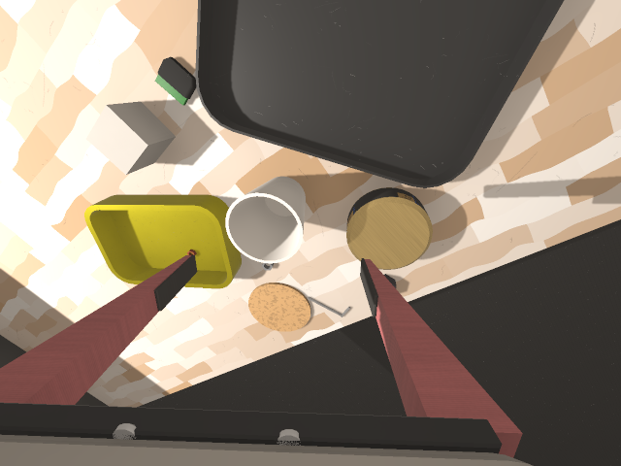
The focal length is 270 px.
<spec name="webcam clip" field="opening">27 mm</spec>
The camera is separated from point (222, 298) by 402 mm.
